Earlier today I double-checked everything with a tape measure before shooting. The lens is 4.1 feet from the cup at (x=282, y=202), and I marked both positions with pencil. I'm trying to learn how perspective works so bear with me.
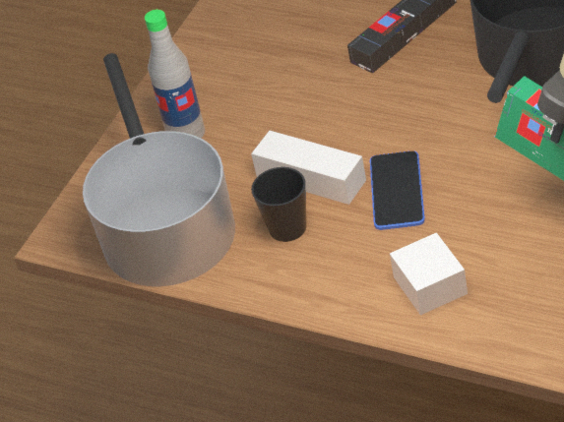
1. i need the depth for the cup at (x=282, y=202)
4.1 feet from the camera.
